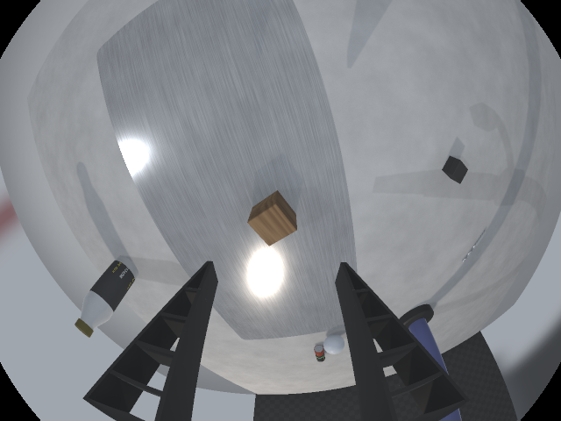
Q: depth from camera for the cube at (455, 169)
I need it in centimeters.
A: 16.1 cm
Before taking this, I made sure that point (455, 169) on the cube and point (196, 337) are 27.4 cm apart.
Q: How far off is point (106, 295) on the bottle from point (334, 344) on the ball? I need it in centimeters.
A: 40.1 cm
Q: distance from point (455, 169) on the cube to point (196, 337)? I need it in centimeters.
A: 27.4 cm
